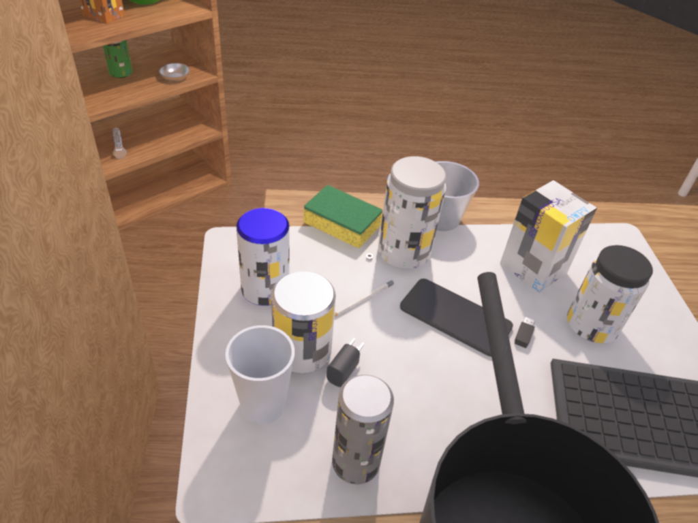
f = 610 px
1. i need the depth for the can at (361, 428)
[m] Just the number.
0.572
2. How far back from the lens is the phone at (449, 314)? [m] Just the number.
0.827
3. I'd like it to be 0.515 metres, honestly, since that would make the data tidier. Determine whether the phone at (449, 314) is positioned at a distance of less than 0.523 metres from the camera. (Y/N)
N.
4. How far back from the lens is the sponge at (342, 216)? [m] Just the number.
0.915
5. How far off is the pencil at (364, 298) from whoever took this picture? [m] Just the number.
0.839
